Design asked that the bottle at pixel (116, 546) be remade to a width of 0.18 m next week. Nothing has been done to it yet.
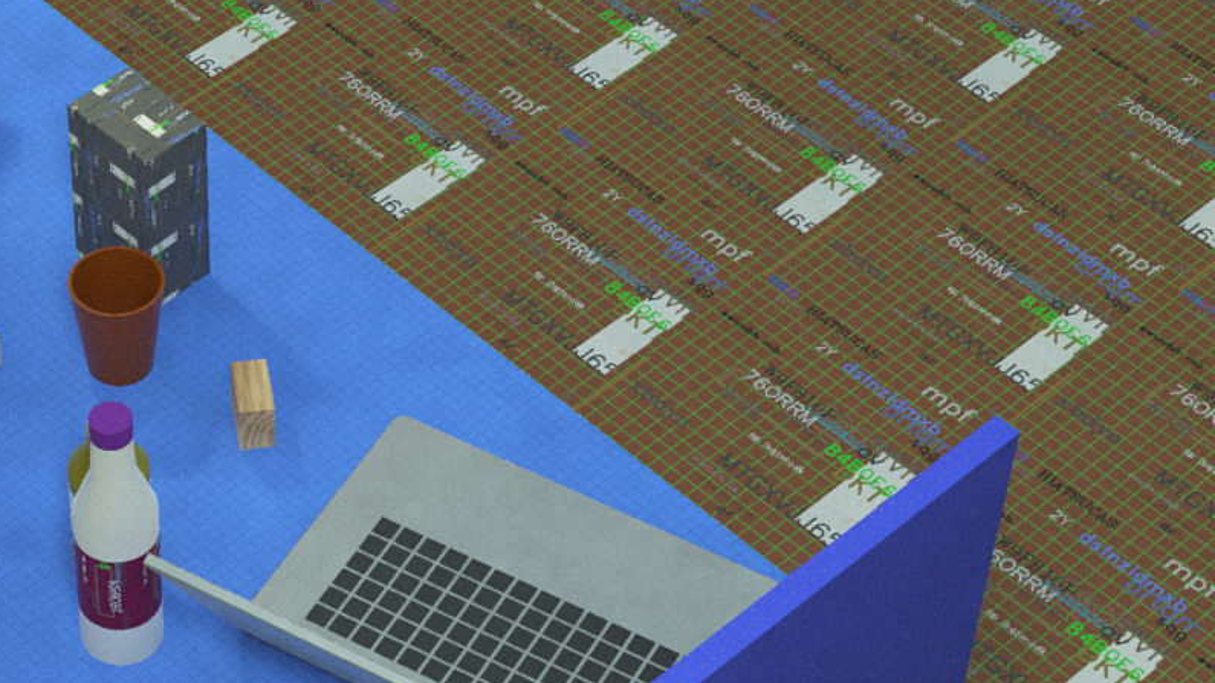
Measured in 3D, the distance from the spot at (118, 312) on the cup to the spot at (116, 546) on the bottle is 0.34 m.
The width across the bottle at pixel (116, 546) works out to 0.06 m.
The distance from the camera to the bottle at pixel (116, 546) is 2.37 m.
